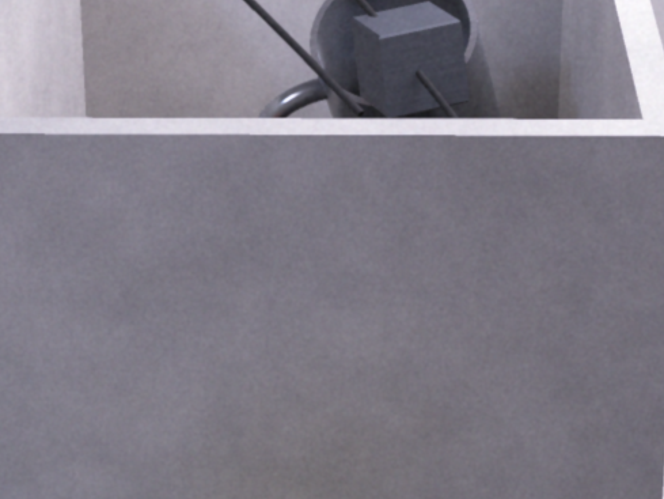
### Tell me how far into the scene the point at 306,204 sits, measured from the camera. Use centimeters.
86.5 cm

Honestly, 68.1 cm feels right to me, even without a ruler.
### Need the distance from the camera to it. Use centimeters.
86.5 cm

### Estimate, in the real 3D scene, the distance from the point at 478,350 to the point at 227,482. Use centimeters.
10.5 cm

